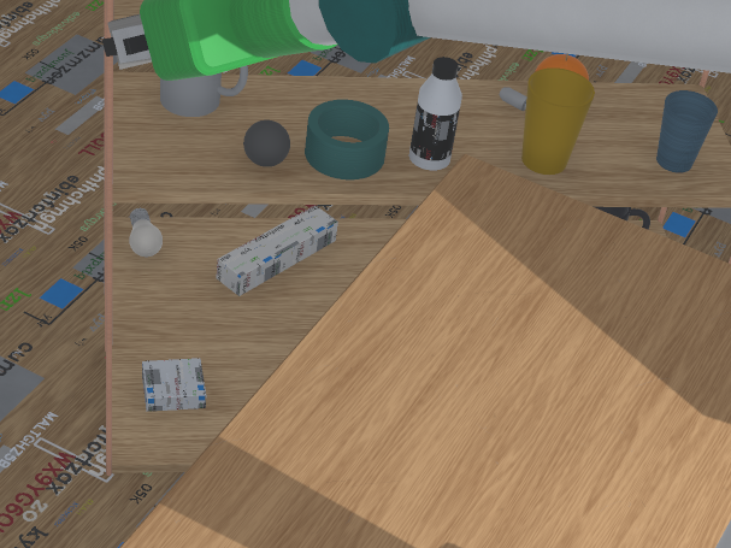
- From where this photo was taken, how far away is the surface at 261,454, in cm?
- I'd estimate 109 cm.
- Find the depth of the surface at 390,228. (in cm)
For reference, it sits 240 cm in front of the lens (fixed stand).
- Based on your figure, 240 cm.
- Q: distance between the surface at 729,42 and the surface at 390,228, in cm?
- 168 cm
